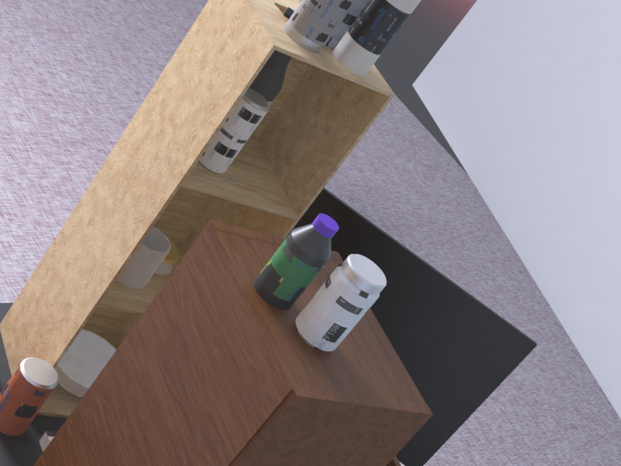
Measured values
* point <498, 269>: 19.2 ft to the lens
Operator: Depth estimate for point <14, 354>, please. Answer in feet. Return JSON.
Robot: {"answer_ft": 6.3}
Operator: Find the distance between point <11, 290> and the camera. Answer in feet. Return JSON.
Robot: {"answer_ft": 11.3}
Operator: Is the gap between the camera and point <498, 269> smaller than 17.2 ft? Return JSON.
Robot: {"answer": false}
